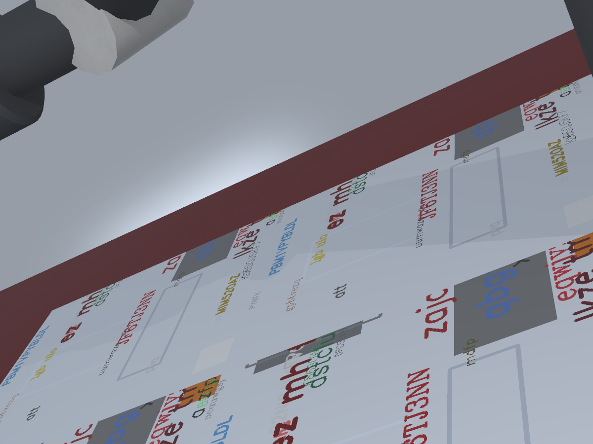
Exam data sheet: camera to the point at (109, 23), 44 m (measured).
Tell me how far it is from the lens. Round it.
That 44 m doesn't fit this picture. I'd estimate 44 cm.
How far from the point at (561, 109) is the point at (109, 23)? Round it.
approx. 63 cm
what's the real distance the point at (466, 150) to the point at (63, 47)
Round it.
approx. 60 cm
